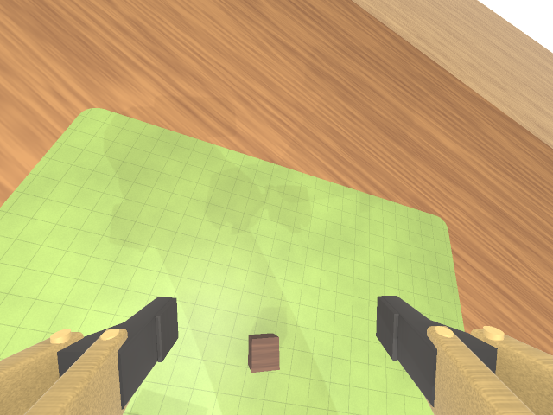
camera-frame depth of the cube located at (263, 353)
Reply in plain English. The cube located at (263, 353) sits about 13.7 cm away.
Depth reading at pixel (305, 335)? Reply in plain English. Looks like 16.4 cm.
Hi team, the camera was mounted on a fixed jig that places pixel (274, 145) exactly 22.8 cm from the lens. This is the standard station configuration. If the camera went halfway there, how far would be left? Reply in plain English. That comes to 11.4 cm.
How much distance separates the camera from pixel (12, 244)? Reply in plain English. That's 14.2 cm.
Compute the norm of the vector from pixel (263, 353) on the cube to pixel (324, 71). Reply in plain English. I get 33.7 cm.
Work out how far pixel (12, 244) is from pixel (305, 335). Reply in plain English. I get 21.2 cm.
